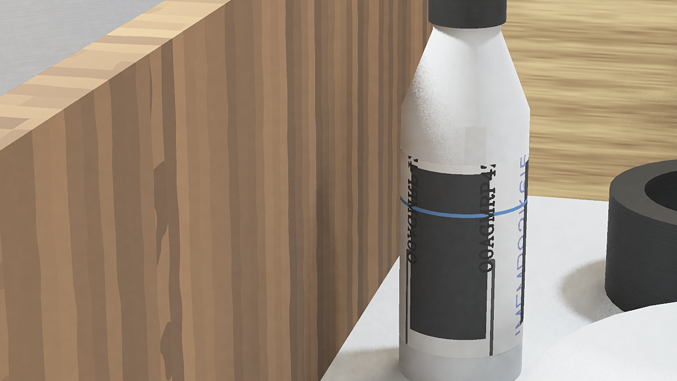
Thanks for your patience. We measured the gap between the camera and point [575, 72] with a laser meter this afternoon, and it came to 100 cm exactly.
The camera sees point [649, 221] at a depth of 62.3 cm.
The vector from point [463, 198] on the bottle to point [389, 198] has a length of 12.3 cm.
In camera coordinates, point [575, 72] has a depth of 100 cm.
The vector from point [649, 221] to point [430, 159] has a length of 11.1 cm.
